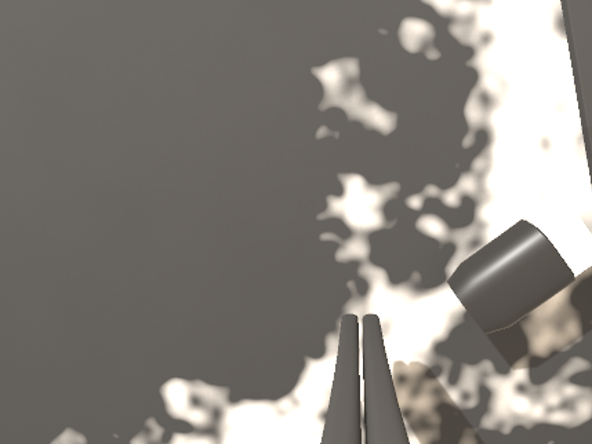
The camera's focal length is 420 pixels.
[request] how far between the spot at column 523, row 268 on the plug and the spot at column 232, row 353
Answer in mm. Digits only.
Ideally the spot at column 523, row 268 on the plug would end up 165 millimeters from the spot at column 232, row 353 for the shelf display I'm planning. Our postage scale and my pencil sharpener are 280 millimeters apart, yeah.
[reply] 85
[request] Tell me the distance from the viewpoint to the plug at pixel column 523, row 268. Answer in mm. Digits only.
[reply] 101
